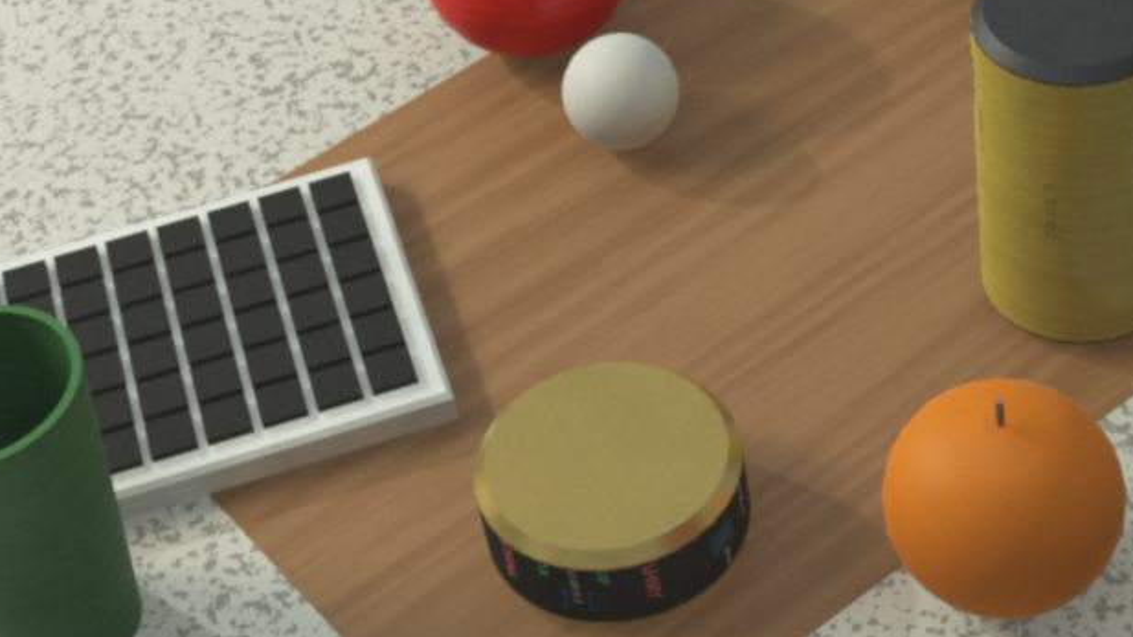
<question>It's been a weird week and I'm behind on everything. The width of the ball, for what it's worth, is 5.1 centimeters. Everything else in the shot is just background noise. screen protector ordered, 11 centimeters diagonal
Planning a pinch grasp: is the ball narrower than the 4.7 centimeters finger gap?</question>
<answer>No.</answer>
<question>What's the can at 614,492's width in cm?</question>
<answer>About 10.2 centimeters.</answer>
